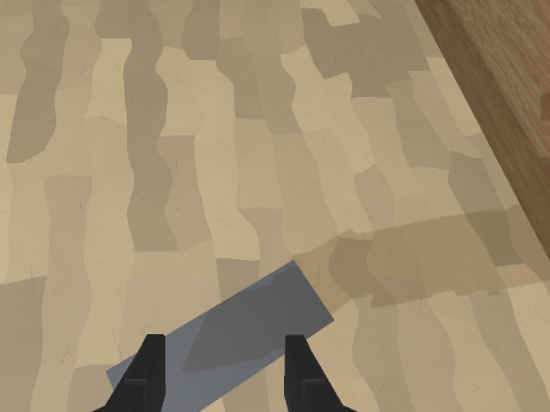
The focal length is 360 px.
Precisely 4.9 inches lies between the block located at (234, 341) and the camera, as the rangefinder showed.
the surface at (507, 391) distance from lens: 6.6 inches
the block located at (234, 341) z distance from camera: 4.9 inches
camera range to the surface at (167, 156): 7.4 inches
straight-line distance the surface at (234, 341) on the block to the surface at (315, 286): 2.3 inches
